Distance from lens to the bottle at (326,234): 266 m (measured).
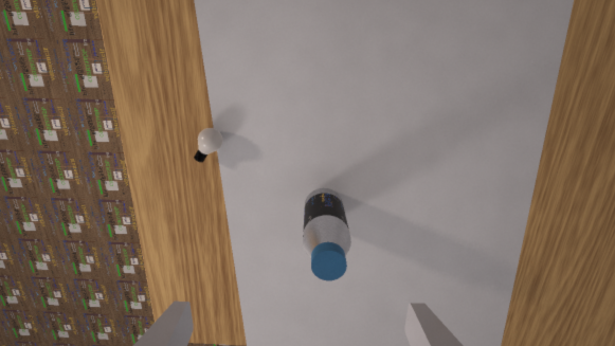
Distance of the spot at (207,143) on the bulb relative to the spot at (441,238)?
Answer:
roughly 298 mm
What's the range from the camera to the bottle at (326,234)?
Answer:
About 266 mm, going by the photo. Is 266 m a typo?
